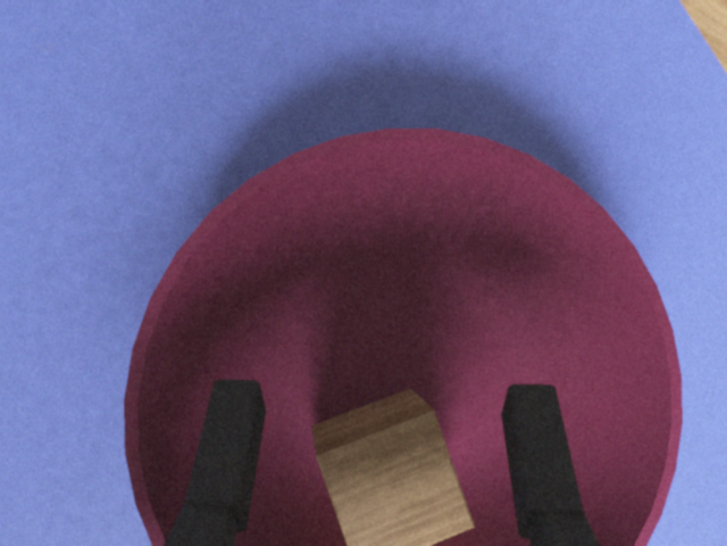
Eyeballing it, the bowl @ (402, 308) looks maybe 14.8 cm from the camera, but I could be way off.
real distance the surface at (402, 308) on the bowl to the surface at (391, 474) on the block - 5 cm
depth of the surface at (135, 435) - 13.7 cm
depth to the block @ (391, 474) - 14.3 cm
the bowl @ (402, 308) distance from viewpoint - 17.6 cm
